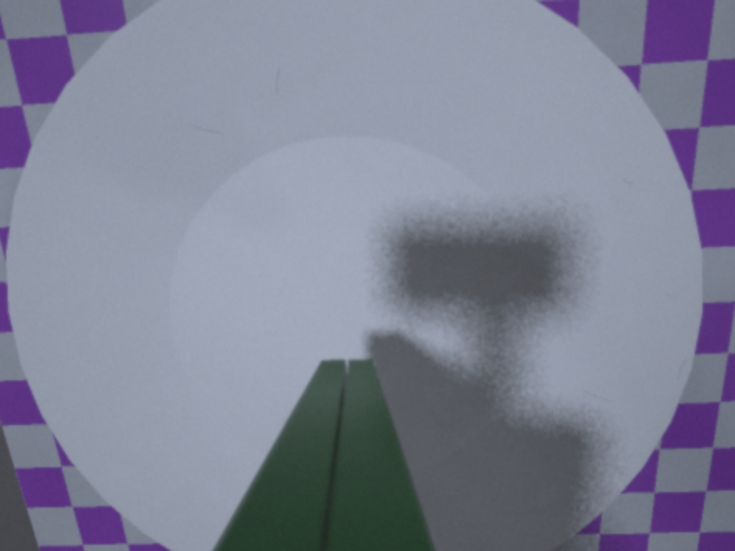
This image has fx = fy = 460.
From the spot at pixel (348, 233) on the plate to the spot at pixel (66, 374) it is 5 in.
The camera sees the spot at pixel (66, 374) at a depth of 7 in.
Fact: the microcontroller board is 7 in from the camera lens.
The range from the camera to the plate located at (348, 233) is 7 in.
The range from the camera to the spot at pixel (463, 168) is 6 in.
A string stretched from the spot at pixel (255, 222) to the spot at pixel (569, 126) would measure 4 in.
